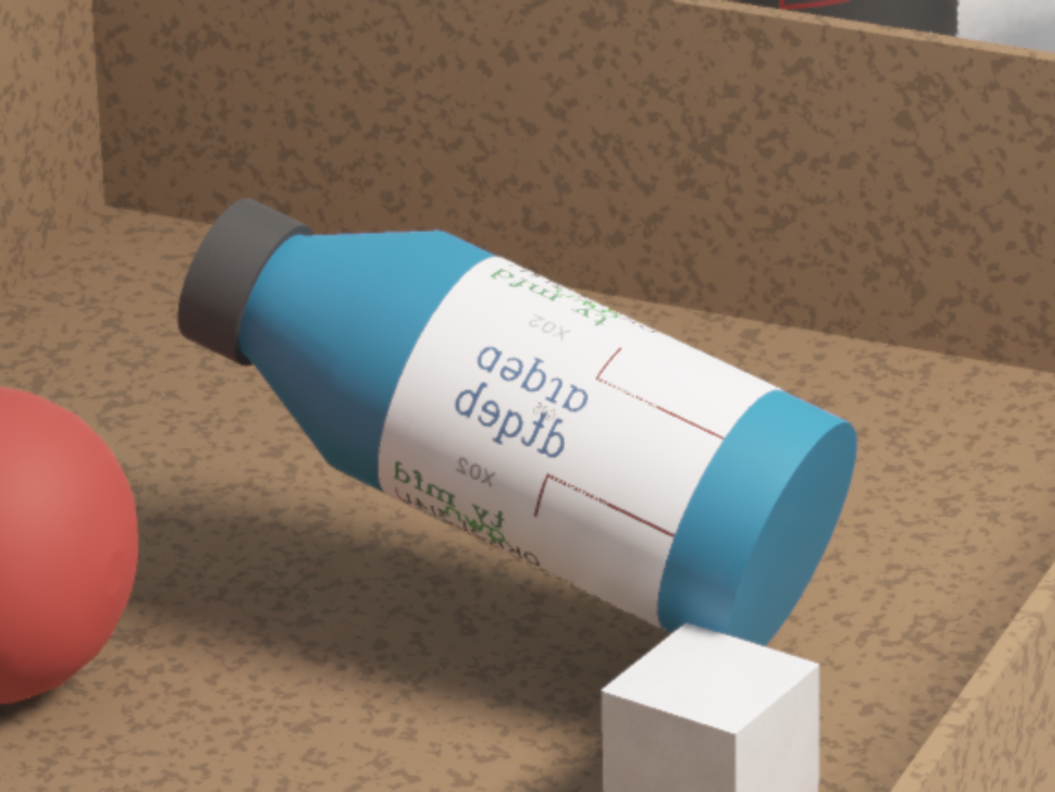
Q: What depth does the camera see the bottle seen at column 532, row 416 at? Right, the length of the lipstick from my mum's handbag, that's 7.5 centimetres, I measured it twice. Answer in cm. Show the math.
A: Actual size ≈ 13.4 cm
Edge pixels: (195, 255), (820, 557)
Apparent size = sqrt((820 - 195)^2 + (557 - 255)^2) = 694 px
Focal length ≈ 5890 px
Depth = focal length * actual size / apparent size = 5890 * 13.4 / 694 = 113.7 cm
